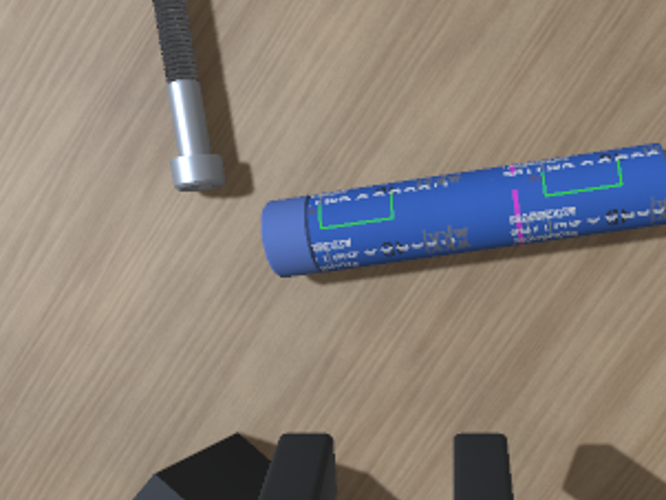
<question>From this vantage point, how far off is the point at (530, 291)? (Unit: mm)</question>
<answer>214 mm</answer>
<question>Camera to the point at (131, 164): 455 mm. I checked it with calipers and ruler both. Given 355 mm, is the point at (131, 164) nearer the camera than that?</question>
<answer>nope</answer>
